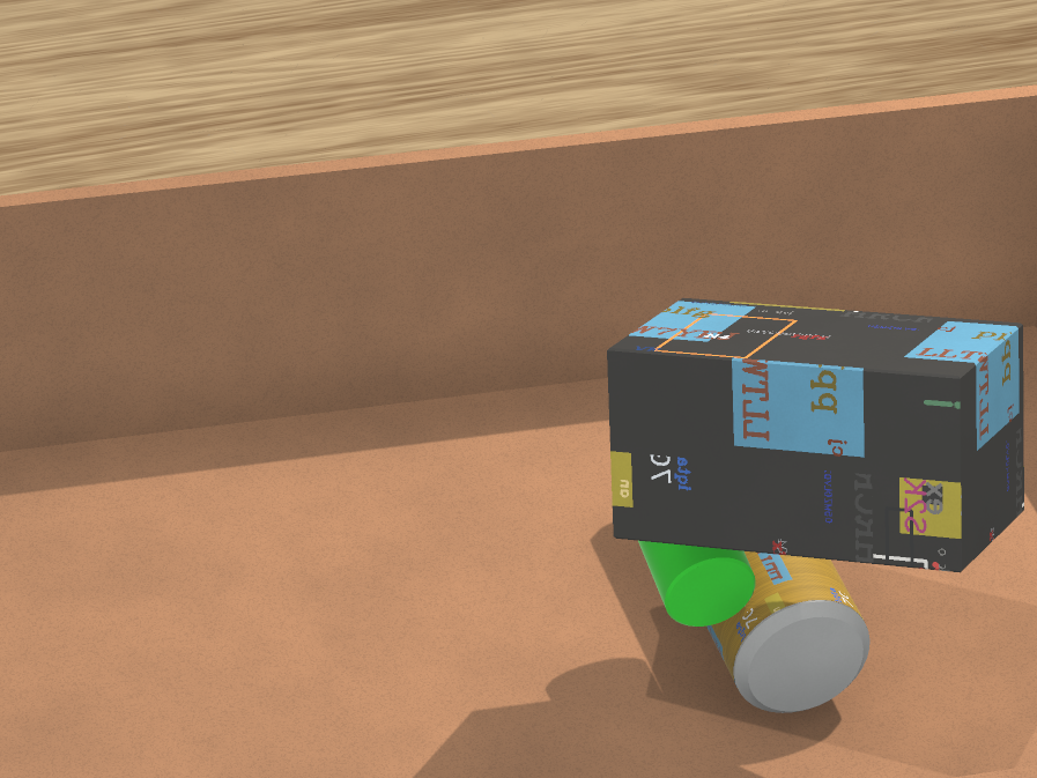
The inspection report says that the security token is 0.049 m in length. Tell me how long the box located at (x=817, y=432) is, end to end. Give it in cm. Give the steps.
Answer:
Depth ≈ 154.4 cm
Edges: (609, 419), (1023, 450)
Span in pixels = √((1023 − 609)² + (450 − 419)²) = 415 px
Focal length ≈ 4360 px
Actual span = depth × span in pixels / focal length = 154.4 × 415 / 4360 = 14.7 cm
